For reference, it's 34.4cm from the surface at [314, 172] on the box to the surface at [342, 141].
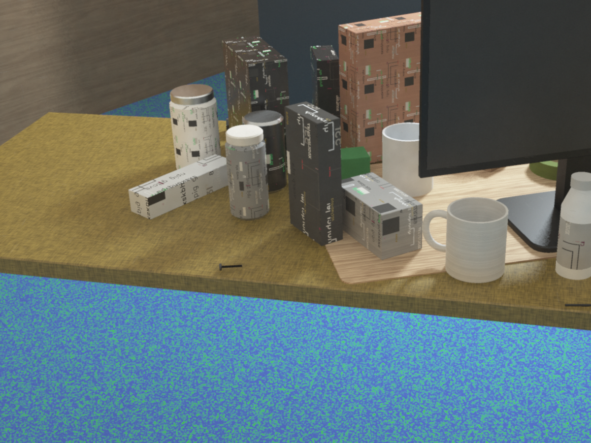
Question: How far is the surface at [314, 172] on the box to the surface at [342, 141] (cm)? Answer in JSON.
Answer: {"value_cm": 34.4}

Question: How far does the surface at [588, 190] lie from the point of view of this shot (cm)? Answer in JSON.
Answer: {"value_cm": 115.8}

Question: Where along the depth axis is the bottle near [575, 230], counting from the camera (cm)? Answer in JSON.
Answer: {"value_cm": 117.2}

